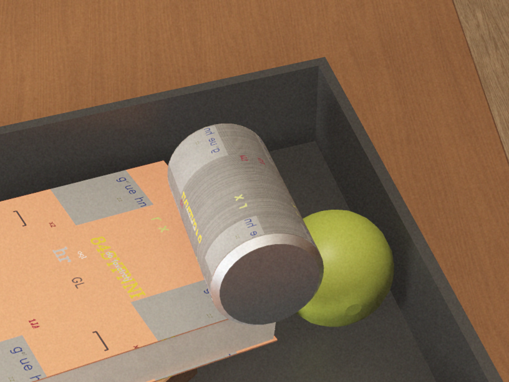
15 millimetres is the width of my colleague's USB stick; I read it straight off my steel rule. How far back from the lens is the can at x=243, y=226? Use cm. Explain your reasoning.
Physical size ≈ 6.4 cm
Edges: (192, 248), (292, 199)
Size in pixels = √((292 − 192)² + (248 − 199)²) = 111 px
Focal length ≈ 1200 px
Depth = focal length × physical size ÷ size in pixels = 1200 × 6.4 ÷ 111 = 69.2 cm
